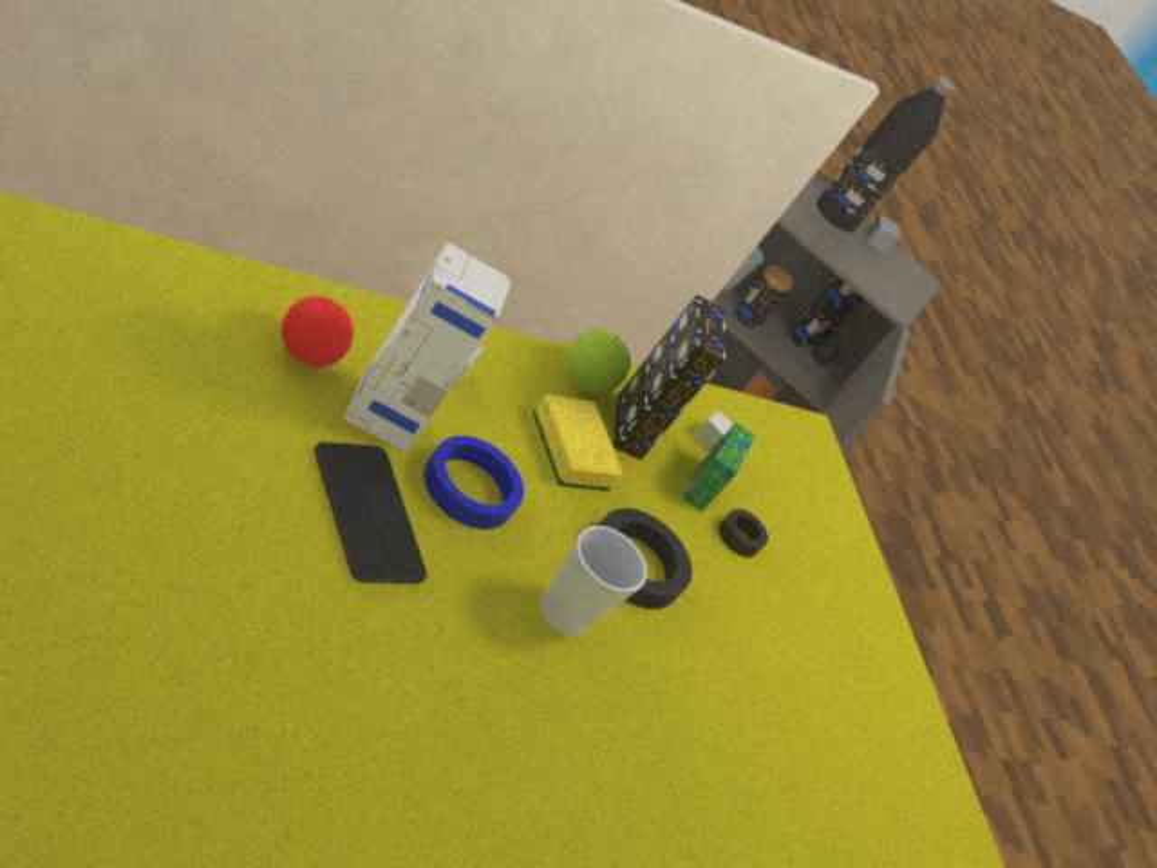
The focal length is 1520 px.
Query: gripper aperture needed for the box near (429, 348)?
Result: Close to 7 cm.
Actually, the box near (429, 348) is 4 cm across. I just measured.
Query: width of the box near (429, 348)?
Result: 4 cm
